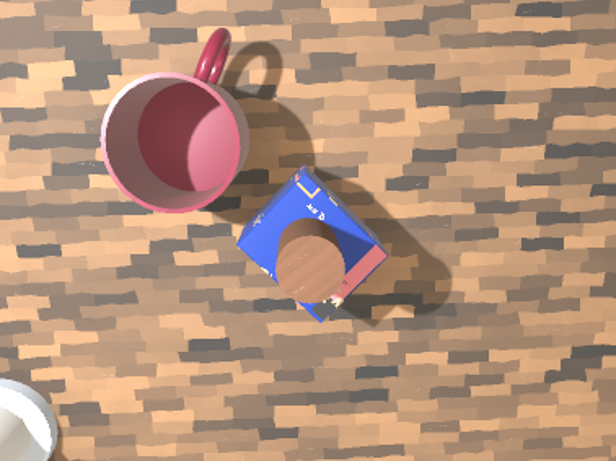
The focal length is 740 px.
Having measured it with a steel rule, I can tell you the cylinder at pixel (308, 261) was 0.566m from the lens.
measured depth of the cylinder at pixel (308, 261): 0.566m
